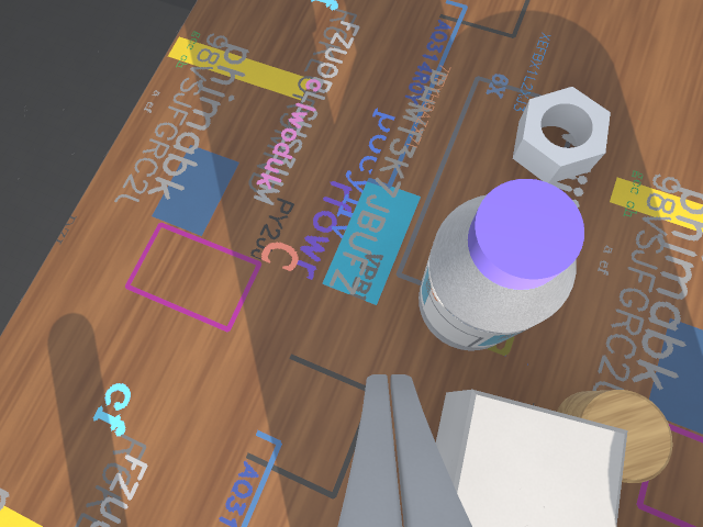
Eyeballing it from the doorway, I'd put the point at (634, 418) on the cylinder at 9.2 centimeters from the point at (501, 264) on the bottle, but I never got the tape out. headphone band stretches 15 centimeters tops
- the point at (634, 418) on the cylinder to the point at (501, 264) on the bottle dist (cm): 10.3
